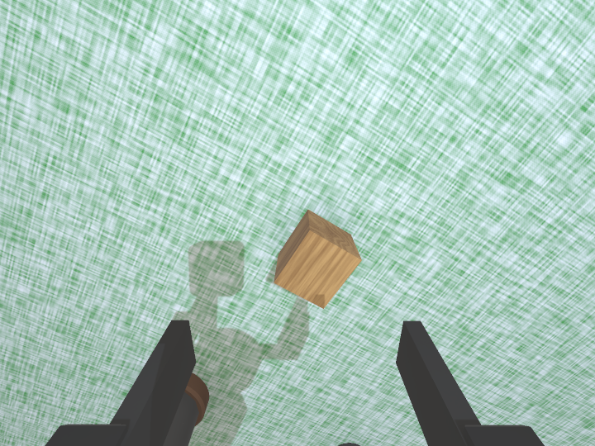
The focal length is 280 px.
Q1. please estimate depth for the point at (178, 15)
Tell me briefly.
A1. Around 208 millimeters.

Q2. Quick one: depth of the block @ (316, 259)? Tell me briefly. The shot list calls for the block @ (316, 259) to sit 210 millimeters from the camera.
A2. 222 millimeters.

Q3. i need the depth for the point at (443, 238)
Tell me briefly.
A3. Depth: 270 millimeters.

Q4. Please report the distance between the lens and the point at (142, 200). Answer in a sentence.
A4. That's 259 millimeters.

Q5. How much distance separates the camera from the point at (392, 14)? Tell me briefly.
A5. 207 millimeters from the camera.

